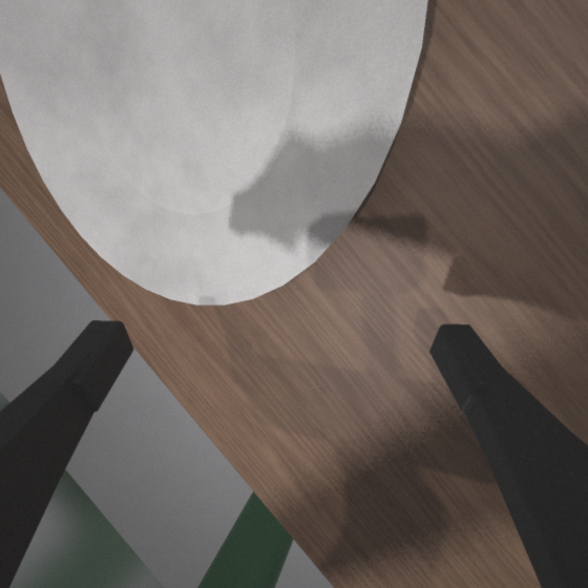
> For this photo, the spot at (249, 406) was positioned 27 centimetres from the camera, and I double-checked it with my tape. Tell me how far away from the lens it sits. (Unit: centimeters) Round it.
27 centimetres.
